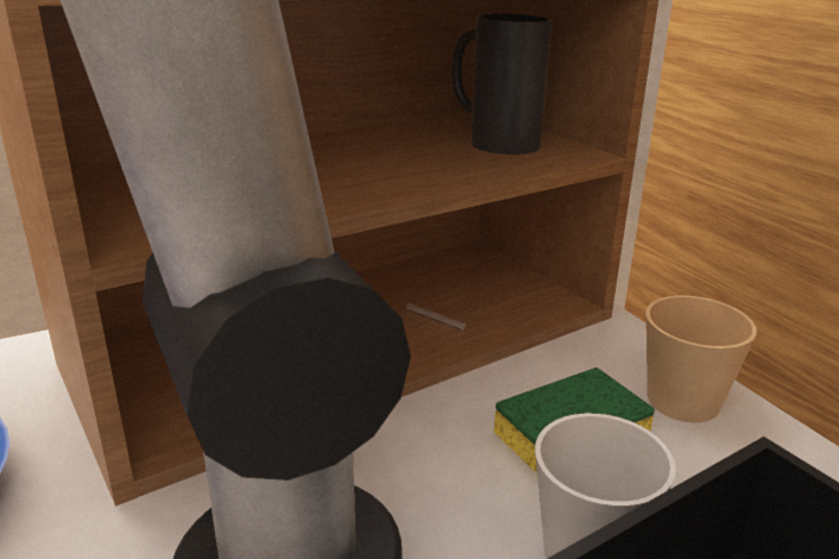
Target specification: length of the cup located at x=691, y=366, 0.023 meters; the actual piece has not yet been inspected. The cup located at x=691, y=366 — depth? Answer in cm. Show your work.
Real size ≈ 10.2 cm
Endpoints: (701, 297), (701, 421)
Apparent size = 421 − 297 = 124 px
Focal length ≈ 720 px
Depth = focal length × real size ÷ apparent size = 720 × 10.2 ÷ 124 = 59.2 cm
